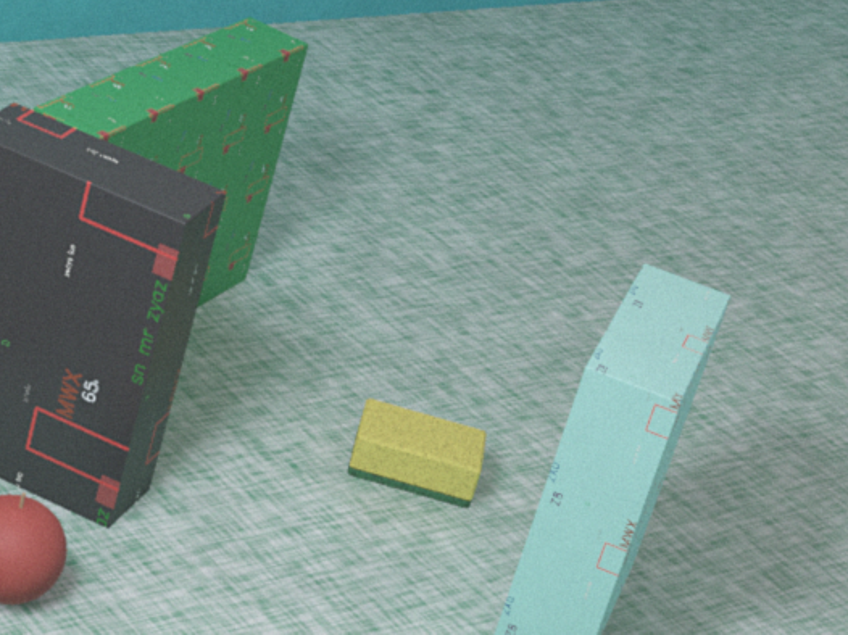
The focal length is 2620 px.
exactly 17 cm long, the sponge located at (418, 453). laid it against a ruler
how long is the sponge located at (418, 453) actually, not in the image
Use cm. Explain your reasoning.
Physical span: about 17.0 cm, as given
No estimate is needed, so the answer is 17.0 cm.
